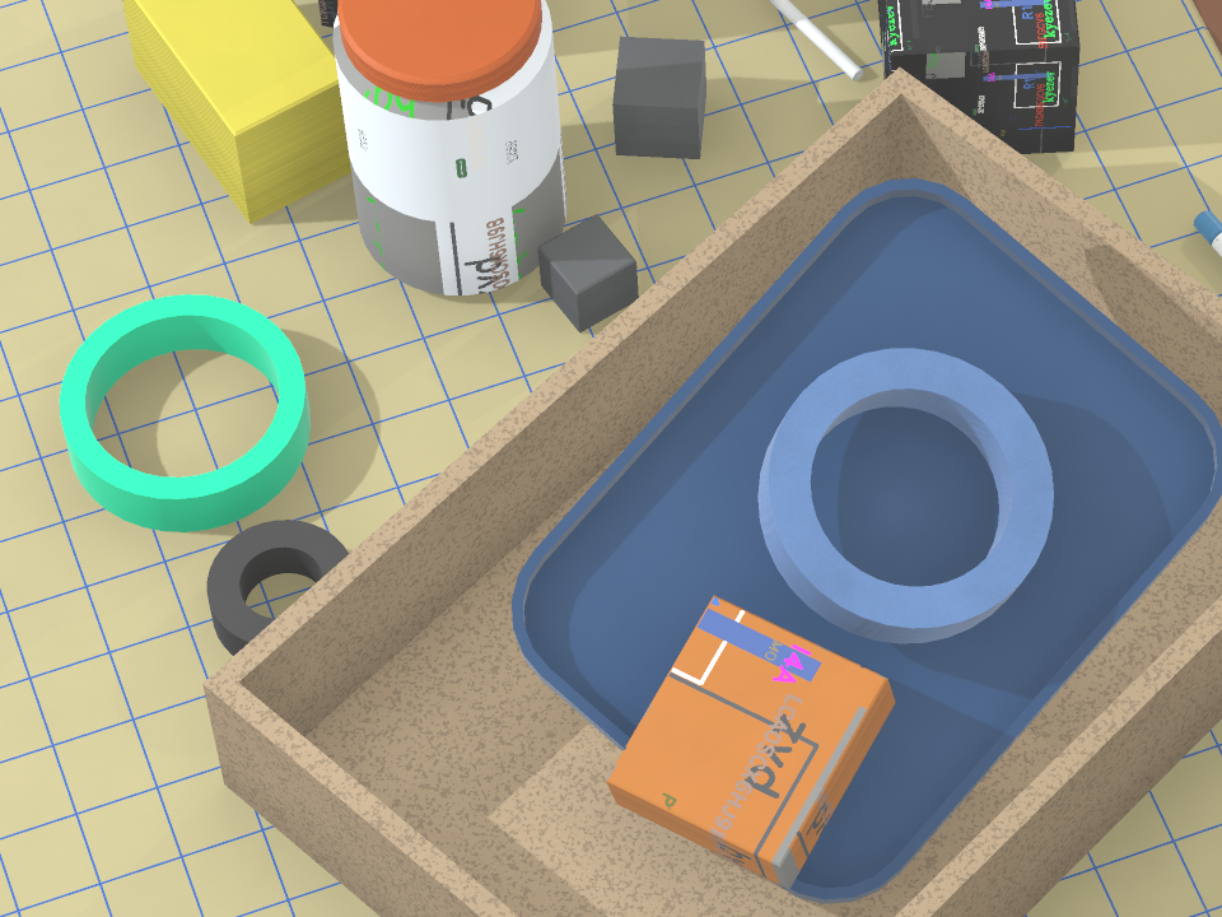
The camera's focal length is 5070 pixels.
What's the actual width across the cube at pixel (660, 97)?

about 0.04 meters

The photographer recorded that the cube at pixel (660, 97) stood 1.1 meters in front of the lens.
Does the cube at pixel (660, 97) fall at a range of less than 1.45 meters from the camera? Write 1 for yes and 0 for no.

1

